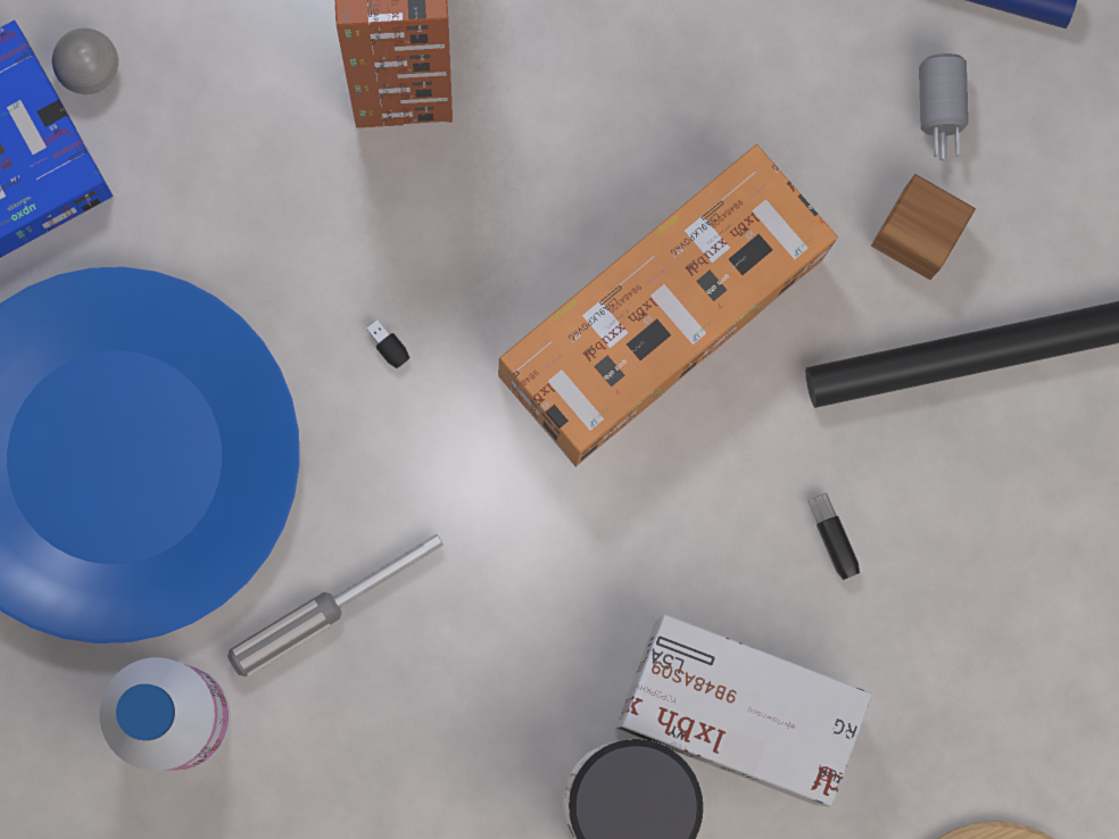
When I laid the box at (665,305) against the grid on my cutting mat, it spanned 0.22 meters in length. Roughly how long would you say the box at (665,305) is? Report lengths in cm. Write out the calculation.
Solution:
Physical size = 22.0 cm (your figure)
There's nothing to calculate: the length is 22.0 cm.
